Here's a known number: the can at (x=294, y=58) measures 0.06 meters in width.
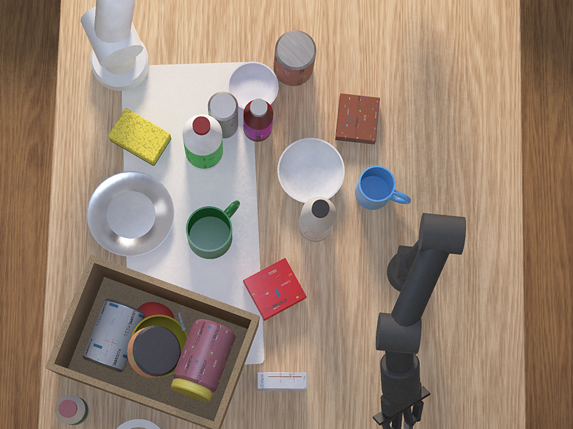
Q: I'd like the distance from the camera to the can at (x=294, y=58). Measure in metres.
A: Around 1.98 meters
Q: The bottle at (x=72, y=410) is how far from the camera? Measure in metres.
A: Around 1.87 meters
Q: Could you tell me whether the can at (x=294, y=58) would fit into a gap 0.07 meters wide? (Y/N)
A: Y
